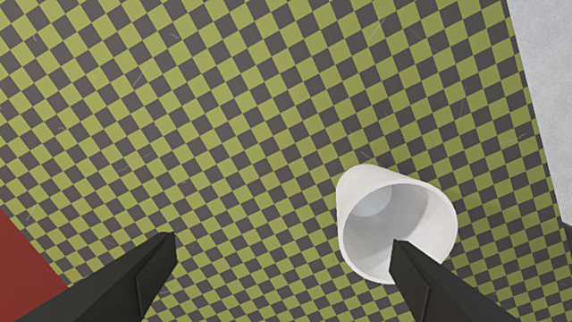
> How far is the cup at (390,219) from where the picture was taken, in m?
0.243 m
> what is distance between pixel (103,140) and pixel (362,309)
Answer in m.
0.337 m
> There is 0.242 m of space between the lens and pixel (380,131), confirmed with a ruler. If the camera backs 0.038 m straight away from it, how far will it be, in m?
0.28 m
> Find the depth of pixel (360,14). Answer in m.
0.216 m
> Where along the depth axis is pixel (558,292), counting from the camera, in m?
0.287 m
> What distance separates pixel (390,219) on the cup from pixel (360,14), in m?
0.188 m
